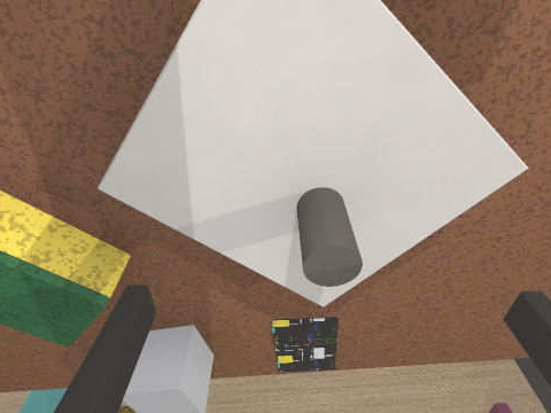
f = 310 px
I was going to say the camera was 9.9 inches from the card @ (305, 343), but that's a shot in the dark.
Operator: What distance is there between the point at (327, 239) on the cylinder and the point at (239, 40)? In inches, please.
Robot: 2.9
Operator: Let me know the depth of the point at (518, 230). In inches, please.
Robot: 7.8
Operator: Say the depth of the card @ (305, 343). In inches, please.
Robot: 10.8
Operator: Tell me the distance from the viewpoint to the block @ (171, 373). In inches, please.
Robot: 9
